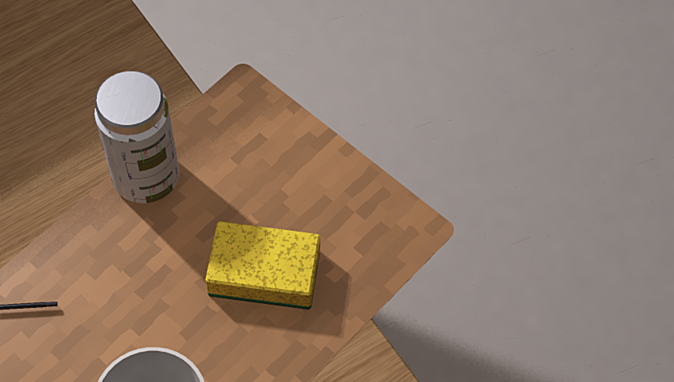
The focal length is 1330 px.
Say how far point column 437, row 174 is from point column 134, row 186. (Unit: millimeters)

Roughly 1017 millimetres.

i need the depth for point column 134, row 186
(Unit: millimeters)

Roughly 1195 millimetres.

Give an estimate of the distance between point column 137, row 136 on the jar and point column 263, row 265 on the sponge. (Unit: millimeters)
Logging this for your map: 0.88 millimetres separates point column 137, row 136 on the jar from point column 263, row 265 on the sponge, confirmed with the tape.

Roughly 157 millimetres. The 0.88 millimetres figure must have the wrong number or unit.

